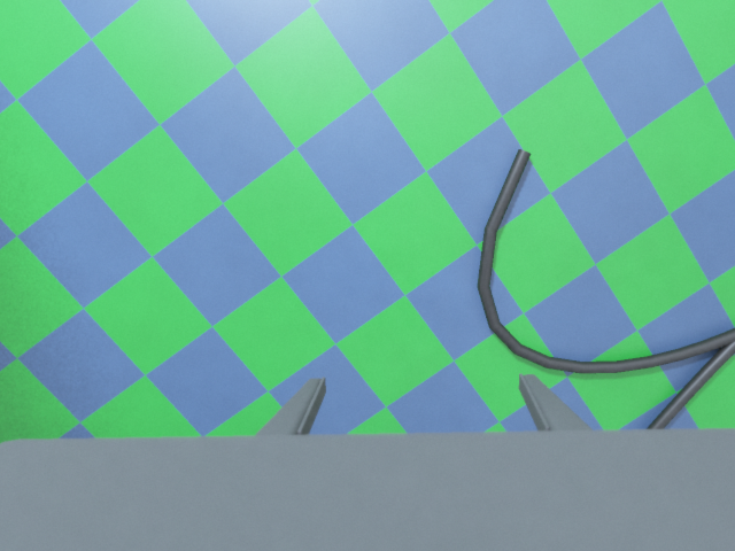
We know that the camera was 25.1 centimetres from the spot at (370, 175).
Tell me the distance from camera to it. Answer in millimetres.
251 millimeters
